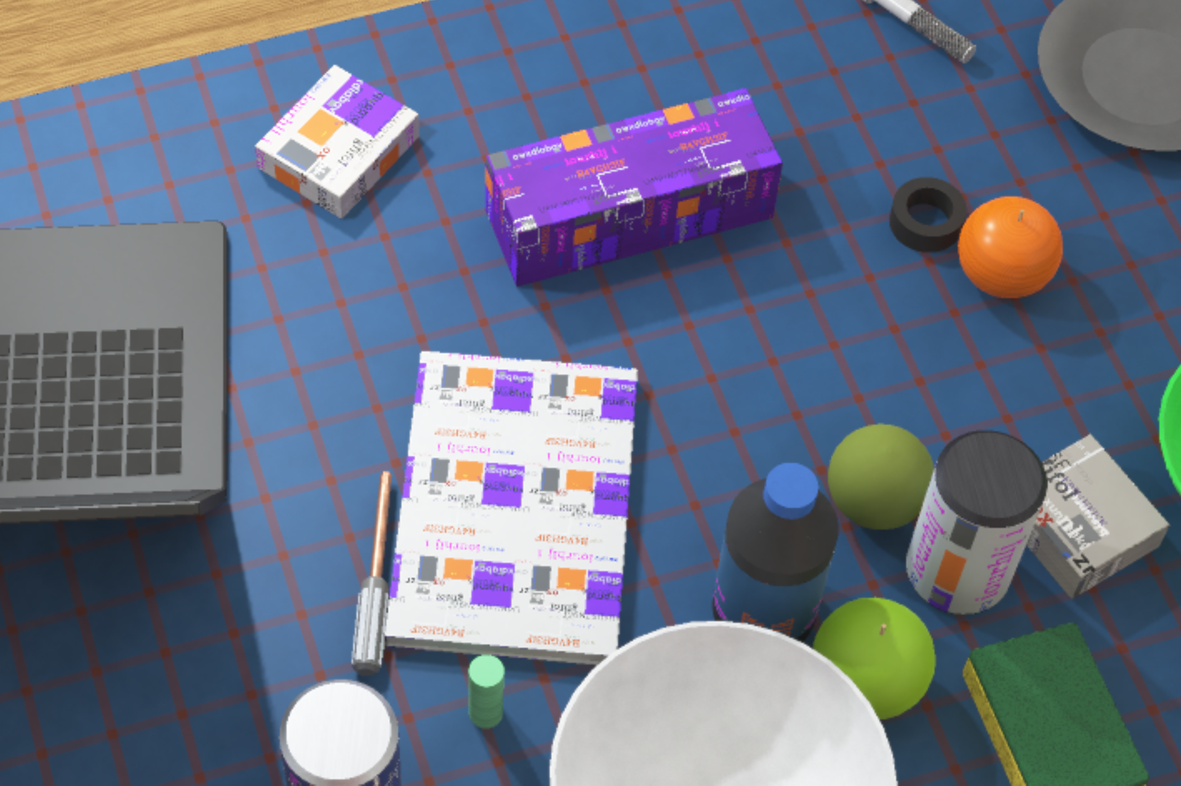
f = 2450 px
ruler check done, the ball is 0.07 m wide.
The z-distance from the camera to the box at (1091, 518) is 1.78 m.
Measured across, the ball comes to 0.07 m.
